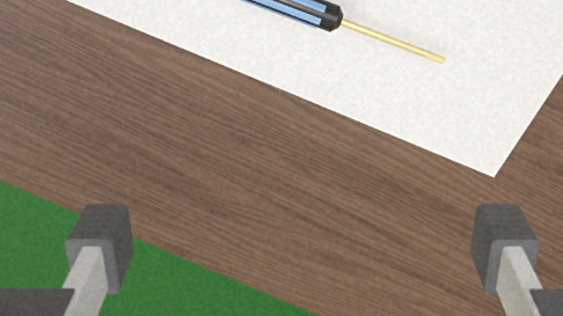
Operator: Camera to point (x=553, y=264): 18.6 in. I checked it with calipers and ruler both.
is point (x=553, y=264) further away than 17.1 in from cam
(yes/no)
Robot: Yes.
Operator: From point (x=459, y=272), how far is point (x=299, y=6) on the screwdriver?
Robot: 9.1 in.
